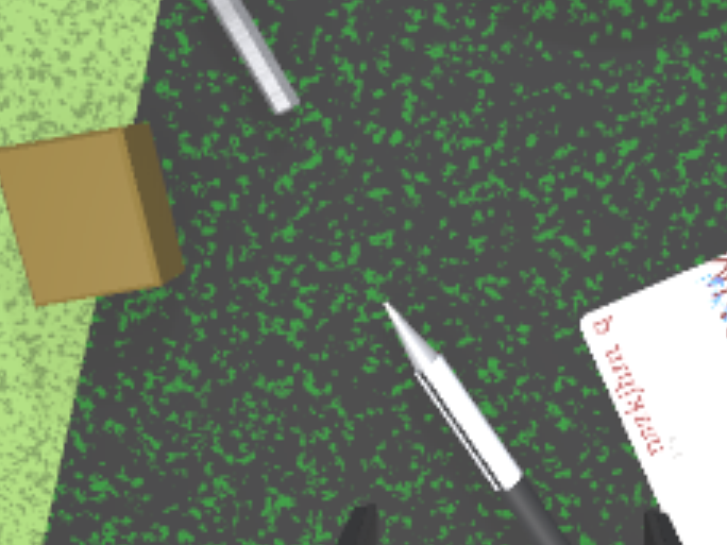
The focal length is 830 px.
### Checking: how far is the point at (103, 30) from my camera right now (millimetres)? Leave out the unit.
218

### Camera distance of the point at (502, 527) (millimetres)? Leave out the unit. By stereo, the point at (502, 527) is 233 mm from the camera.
233

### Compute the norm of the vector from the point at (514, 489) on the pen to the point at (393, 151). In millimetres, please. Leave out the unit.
95

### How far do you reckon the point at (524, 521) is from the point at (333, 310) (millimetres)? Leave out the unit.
76

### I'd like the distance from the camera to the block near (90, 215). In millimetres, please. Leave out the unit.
209

